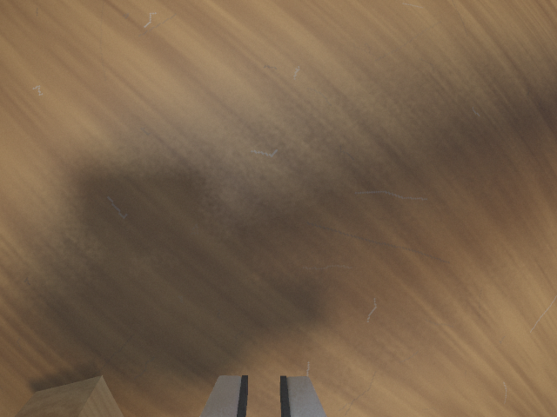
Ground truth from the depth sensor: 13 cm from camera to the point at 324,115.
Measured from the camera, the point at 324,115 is 13 cm away.
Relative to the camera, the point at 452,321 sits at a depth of 14.2 cm.
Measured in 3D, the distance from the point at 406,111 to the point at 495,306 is 10.2 cm.
